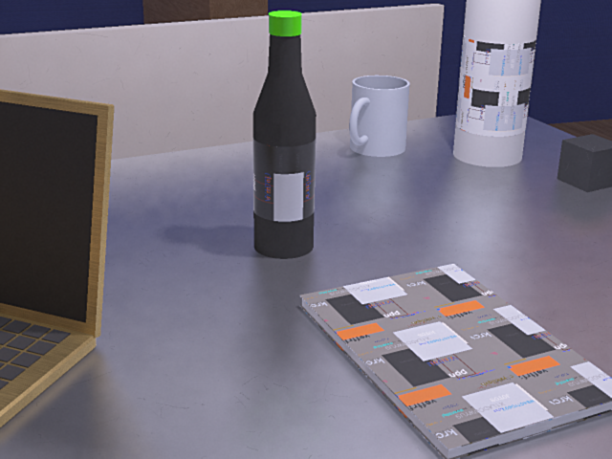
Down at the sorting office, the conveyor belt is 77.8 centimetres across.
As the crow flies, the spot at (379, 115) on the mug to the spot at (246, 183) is 20 centimetres.
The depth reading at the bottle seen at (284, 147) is 83.6 centimetres.
